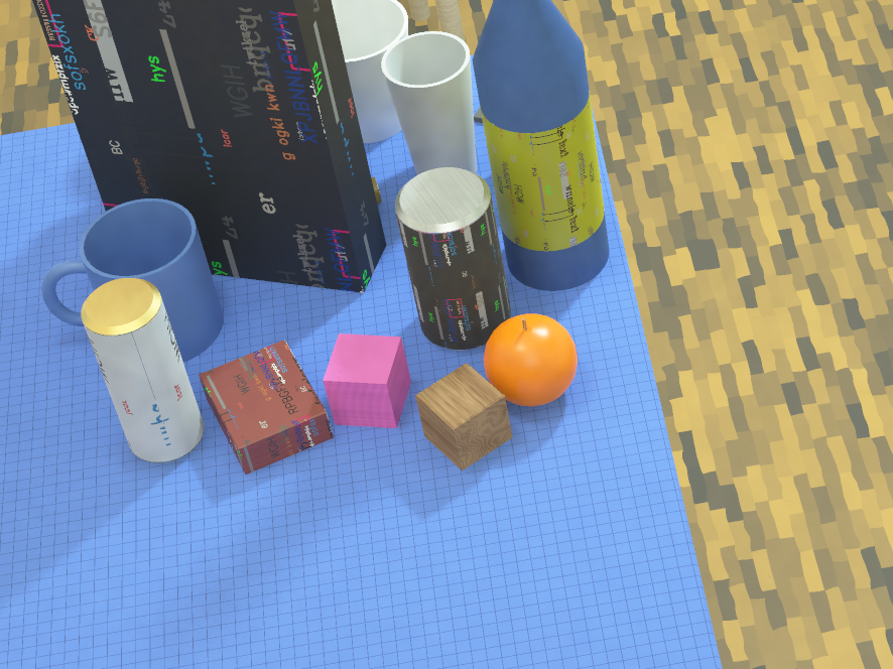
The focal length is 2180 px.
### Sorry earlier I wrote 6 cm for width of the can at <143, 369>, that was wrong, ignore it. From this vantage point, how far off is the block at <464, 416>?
~145 cm

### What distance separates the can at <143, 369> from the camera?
~143 cm

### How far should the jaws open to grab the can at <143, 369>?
~5 cm

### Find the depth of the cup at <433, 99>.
~159 cm

